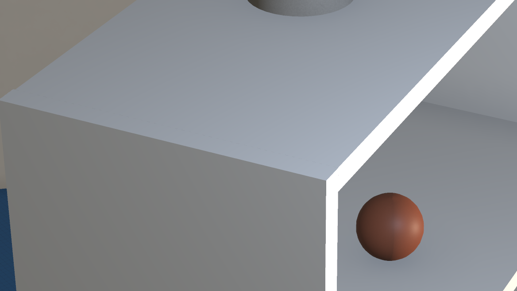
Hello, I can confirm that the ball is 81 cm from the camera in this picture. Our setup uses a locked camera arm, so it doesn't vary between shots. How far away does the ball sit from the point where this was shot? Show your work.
Distance from the camera = 81.0 cm (given)
There's nothing to calculate: the depth is 81.0 cm.
